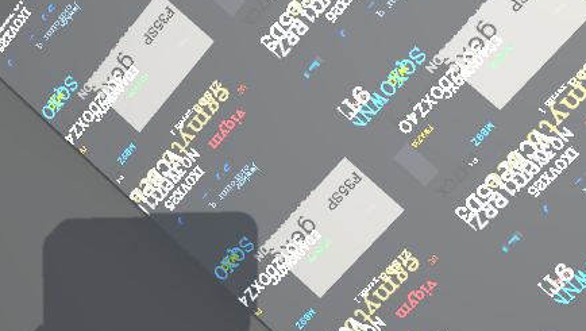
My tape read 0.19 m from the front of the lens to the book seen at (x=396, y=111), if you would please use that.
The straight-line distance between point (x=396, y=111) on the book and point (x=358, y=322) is 0.07 m.
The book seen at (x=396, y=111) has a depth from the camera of 0.19 m.
